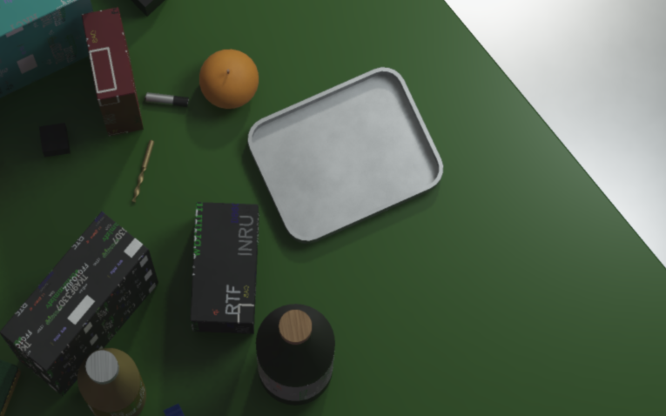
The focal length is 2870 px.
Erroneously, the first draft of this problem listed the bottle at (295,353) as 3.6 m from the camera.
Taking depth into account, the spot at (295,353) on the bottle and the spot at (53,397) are 0.34 m apart.
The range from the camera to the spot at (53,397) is 2.91 m.
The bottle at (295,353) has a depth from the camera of 2.69 m.
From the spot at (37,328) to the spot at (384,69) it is 0.49 m.
